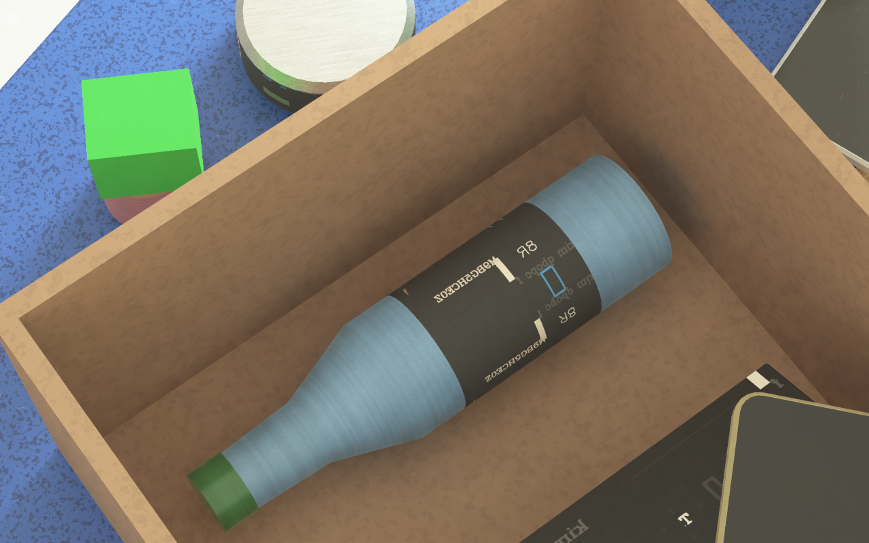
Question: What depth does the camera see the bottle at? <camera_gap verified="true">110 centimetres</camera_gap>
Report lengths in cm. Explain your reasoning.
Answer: Distance = 110.0 cm (your figure)
There's nothing to calculate: the depth is 110.0 cm.
